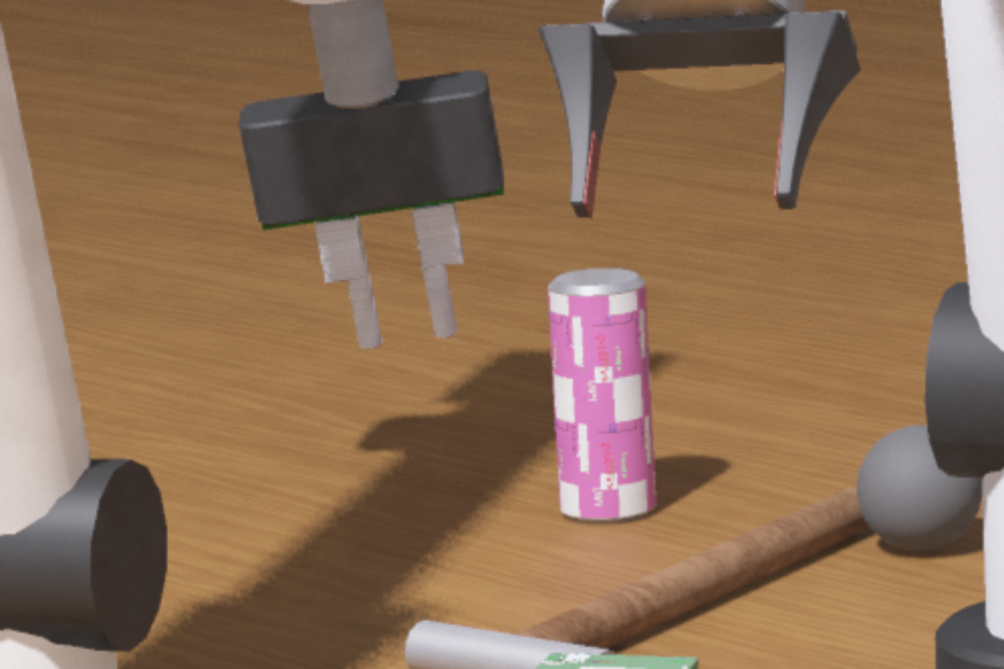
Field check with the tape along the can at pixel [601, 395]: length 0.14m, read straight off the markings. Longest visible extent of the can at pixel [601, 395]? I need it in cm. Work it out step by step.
Actual size = 14.0 cm, as given
There's nothing to calculate: the length is 14.0 cm.
